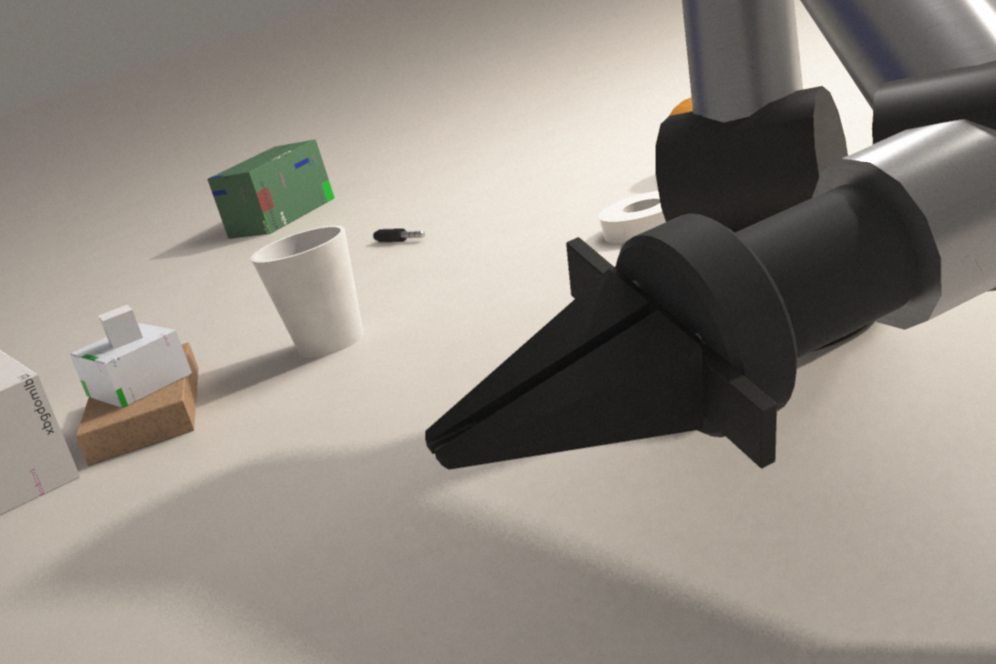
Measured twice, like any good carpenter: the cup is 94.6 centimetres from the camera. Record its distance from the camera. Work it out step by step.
Distance from the camera ≈ 94.6 cm (as stated)
There's nothing to calculate: the depth is 94.6 cm.
